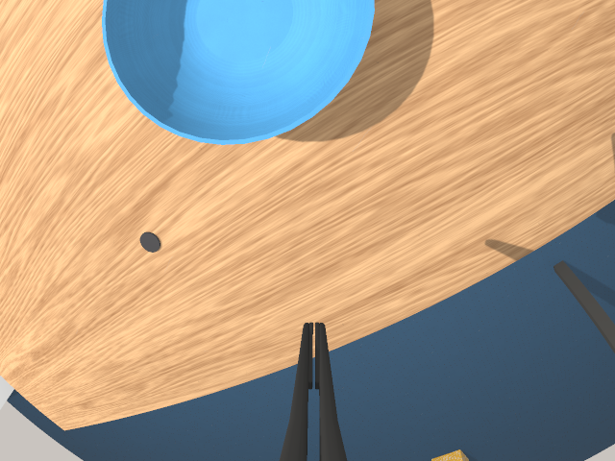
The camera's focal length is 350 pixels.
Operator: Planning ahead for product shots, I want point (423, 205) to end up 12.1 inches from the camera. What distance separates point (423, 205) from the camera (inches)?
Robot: 10.9
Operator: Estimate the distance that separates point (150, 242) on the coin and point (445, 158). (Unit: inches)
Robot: 10.7
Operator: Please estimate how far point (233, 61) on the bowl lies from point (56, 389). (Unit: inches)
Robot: 25.7
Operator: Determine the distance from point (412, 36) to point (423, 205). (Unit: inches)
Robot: 5.3
